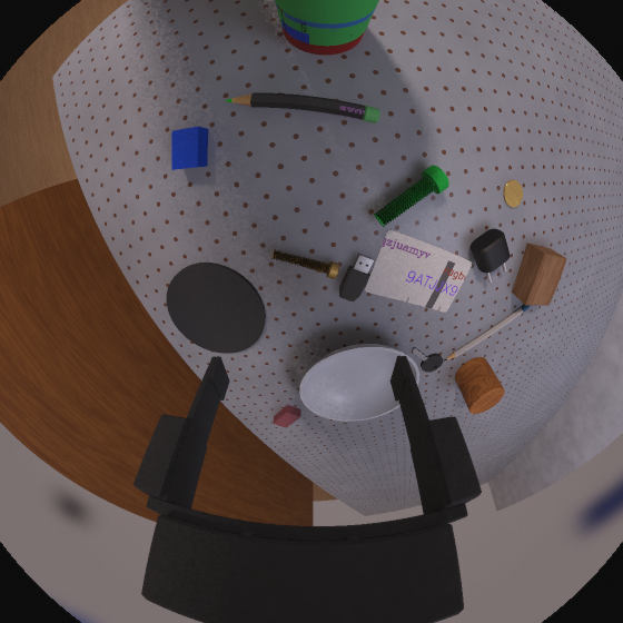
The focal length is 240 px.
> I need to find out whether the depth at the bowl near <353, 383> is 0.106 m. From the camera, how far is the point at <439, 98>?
Approximately 0.102 m.
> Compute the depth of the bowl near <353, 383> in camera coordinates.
Approximately 0.25 m.
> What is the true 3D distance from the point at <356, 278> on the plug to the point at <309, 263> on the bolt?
Approximately 0.037 m.
